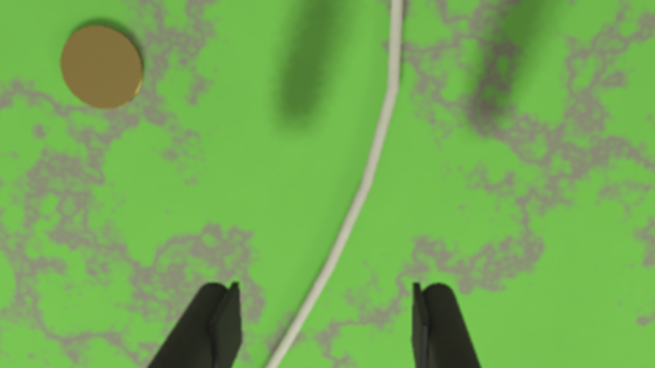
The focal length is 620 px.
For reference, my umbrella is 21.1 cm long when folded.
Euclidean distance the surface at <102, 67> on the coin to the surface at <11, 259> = 7.4 cm
